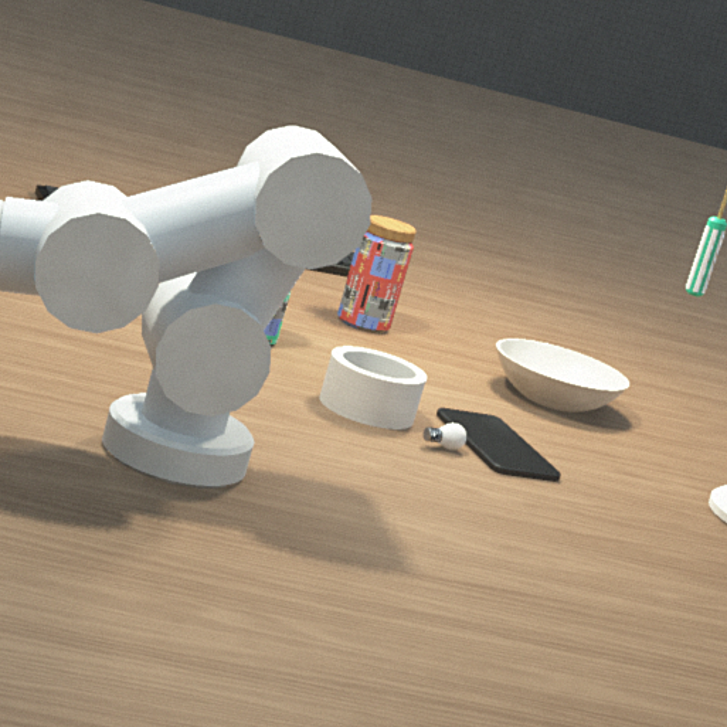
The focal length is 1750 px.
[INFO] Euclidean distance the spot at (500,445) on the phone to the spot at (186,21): 3.12 meters.
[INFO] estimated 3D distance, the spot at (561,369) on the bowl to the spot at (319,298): 0.31 meters.
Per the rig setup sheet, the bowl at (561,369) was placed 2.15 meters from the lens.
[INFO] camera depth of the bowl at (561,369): 2.15 meters.
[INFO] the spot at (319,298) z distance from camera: 2.26 meters.
